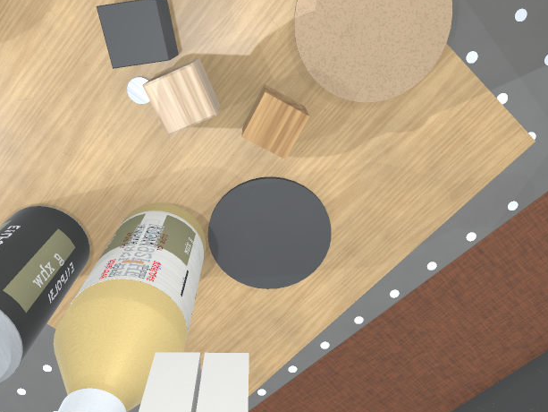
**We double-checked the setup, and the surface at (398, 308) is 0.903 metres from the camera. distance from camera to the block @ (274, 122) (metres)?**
0.218

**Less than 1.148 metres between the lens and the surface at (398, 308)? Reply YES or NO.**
YES

